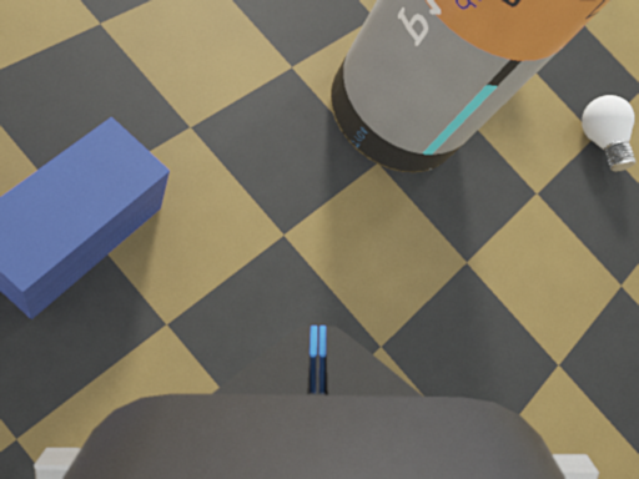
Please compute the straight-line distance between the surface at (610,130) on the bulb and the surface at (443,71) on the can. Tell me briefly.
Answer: Looks like 13.9 centimeters.
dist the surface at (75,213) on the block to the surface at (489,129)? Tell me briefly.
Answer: Looks like 20.4 centimeters.
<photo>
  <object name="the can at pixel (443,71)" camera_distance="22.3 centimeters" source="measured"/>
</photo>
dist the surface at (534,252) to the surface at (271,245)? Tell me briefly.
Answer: I get 12.6 centimeters.
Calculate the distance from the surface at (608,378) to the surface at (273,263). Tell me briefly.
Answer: Straight line: 15.8 centimeters.
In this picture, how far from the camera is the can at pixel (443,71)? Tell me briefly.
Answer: You said it's 22.3 centimeters.
